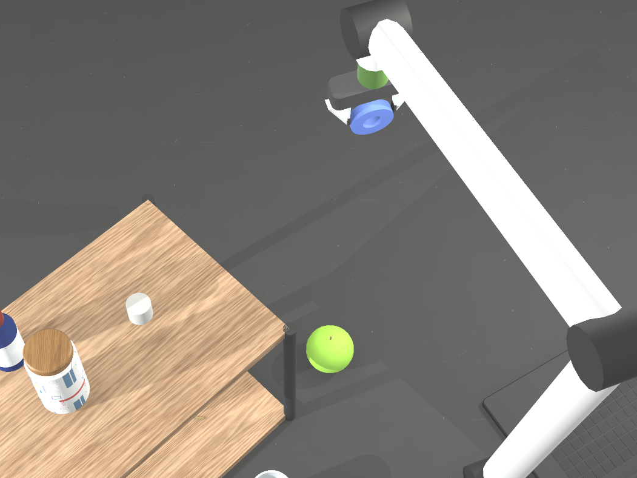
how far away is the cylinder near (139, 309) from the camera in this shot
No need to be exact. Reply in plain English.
Roughly 5 ft.
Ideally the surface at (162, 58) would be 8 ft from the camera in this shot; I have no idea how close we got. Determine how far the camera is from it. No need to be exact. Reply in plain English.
It's 7 ft away.
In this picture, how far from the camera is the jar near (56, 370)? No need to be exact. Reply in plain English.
I'd say 4 ft.
